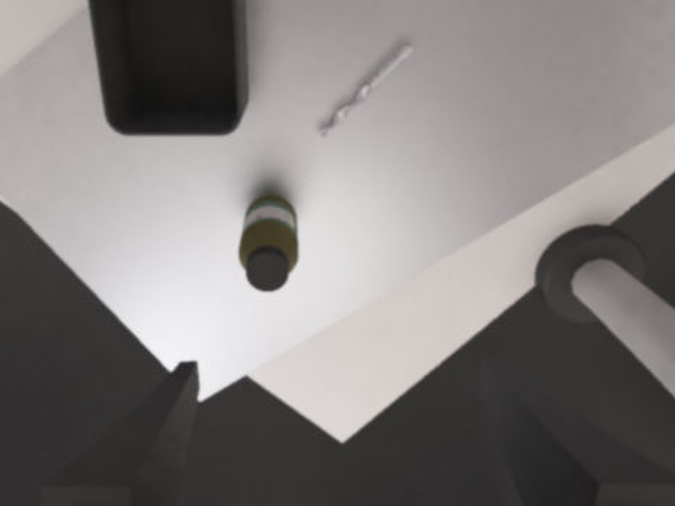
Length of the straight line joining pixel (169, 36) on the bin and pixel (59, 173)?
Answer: 14.4 centimeters.
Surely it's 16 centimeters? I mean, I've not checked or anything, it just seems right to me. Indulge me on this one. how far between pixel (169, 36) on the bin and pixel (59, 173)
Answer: 14.4 centimeters.
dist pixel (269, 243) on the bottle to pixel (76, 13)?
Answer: 21.9 centimeters.
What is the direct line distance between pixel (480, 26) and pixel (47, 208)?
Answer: 37.4 centimeters.
